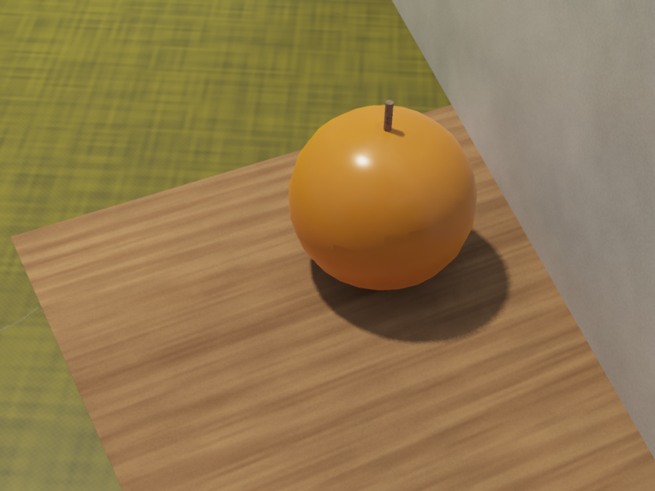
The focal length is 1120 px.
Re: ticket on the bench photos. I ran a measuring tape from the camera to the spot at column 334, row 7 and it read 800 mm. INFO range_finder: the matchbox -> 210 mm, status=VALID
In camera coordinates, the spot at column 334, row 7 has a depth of 800 mm.
